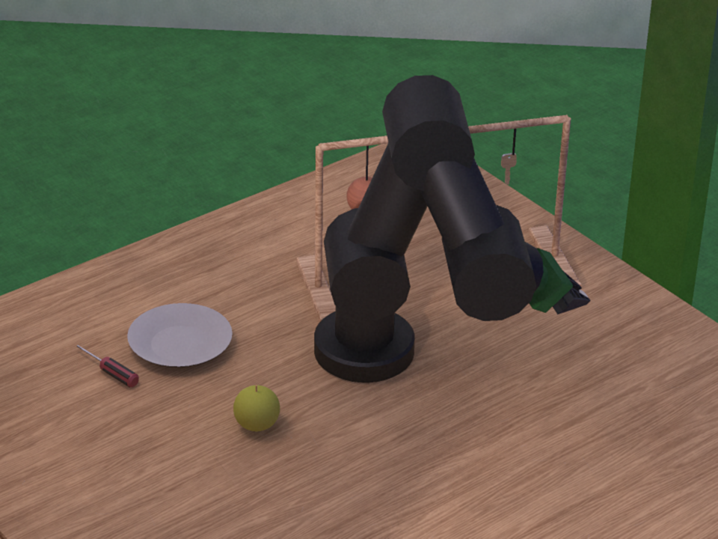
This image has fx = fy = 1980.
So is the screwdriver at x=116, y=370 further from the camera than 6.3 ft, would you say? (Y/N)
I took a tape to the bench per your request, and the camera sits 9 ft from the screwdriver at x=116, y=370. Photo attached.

Y

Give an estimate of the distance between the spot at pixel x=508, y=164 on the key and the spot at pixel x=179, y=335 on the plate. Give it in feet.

1.8 ft

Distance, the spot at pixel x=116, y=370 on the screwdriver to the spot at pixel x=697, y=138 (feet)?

5.1 ft

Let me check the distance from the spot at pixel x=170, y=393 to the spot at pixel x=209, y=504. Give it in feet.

0.8 ft

